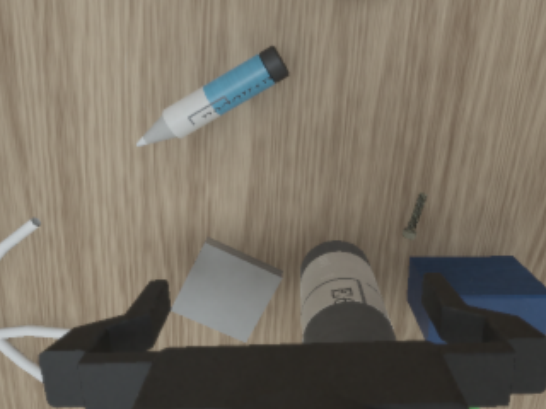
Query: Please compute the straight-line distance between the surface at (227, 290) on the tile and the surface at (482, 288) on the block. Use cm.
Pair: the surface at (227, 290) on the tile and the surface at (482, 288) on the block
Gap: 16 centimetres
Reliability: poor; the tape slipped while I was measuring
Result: Close to 14 centimetres.
